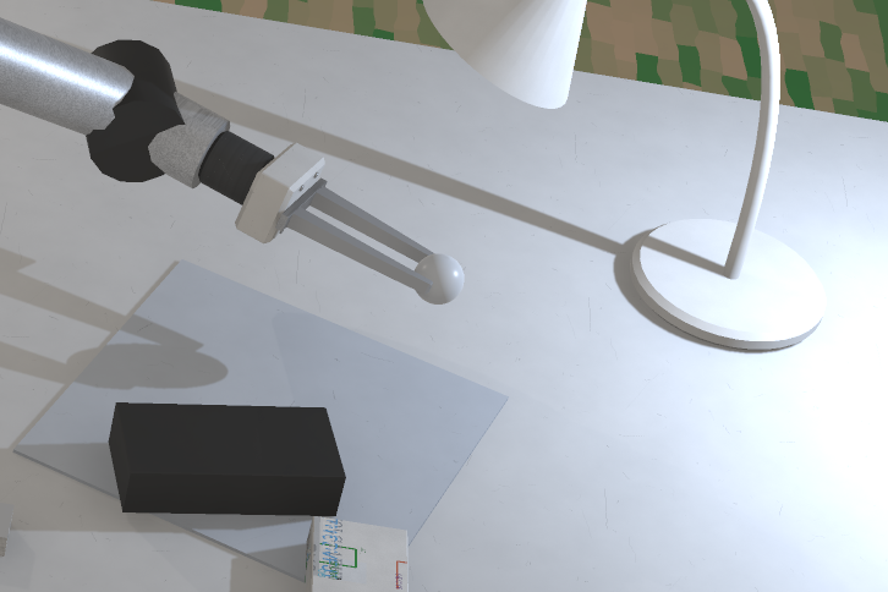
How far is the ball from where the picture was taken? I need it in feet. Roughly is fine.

7 ft.

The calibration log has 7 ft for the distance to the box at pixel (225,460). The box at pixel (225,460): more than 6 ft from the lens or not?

Yes.

